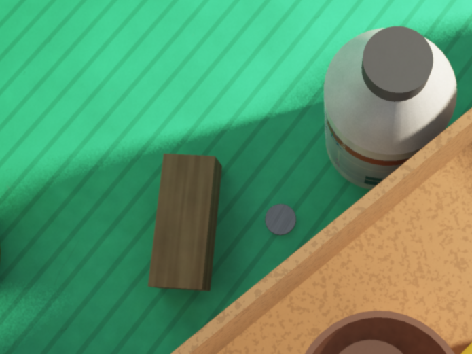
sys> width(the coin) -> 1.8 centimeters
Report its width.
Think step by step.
Actual size ≈ 1.8 cm (as stated)
There's nothing to calculate: the width is 1.8 cm.
